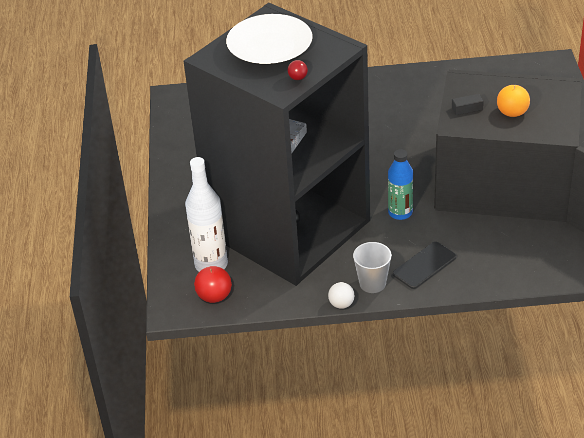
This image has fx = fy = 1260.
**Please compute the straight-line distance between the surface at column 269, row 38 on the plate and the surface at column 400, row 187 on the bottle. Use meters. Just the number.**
0.48

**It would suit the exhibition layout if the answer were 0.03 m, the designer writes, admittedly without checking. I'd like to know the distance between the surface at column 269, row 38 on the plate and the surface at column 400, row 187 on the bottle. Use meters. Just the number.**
0.48

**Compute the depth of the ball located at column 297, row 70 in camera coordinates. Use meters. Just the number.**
2.49

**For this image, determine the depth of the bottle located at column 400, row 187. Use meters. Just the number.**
2.86

